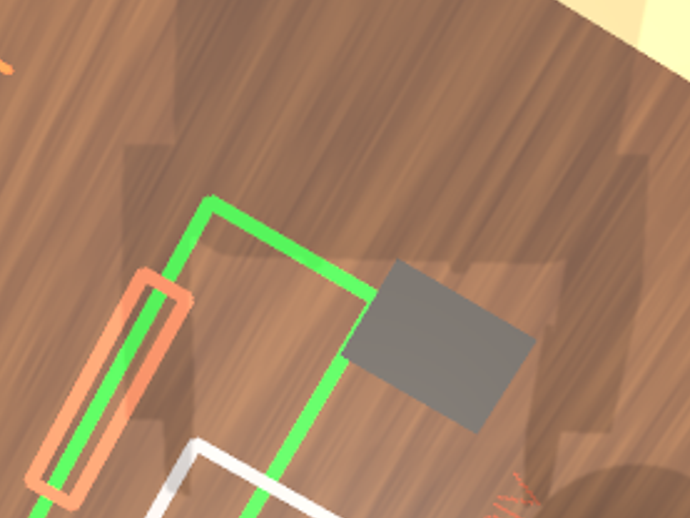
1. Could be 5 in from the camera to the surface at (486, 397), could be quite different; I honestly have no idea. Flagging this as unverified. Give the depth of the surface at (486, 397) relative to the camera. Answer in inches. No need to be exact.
7 in
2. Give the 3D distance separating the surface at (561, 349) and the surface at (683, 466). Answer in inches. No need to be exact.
2 in
